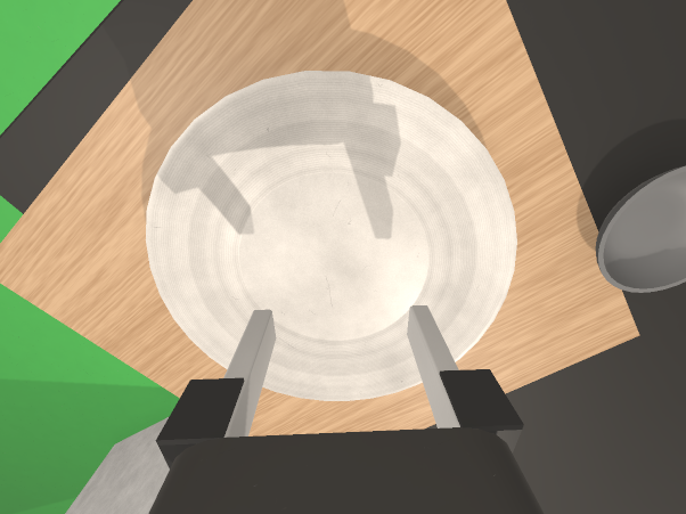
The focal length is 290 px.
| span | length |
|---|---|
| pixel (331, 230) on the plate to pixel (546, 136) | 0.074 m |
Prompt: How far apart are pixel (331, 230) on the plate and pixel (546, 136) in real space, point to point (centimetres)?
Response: 7.4

